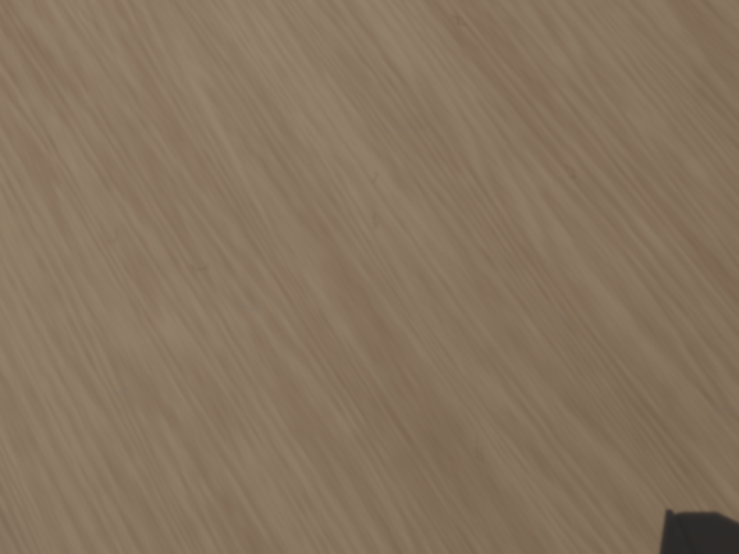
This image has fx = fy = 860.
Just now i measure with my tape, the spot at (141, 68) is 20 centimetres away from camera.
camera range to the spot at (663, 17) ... 18.8 centimetres
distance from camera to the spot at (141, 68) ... 20 centimetres
